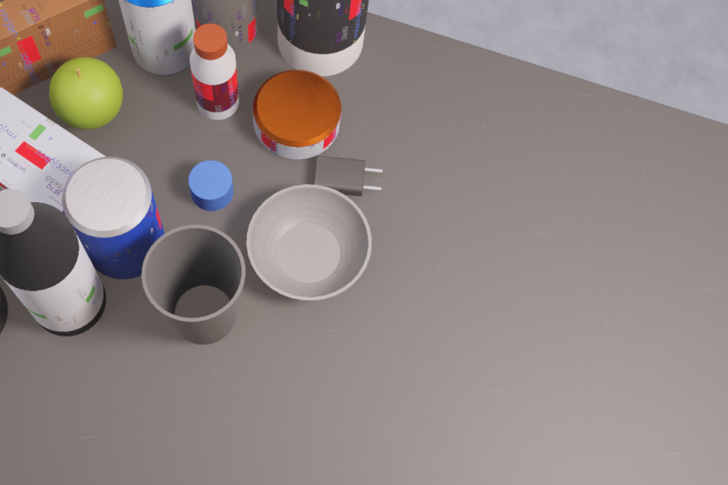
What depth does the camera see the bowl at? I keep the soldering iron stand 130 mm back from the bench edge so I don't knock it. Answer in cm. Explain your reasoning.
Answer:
True span: about 11.3 cm
Edges: (247, 242), (371, 242)
Apparent span = 371 - 247 = 124 px
Focal length: about 960 px
Distance = focal length * true span / apparent span = 960 * 11.3 / 124 = 87.5 cm
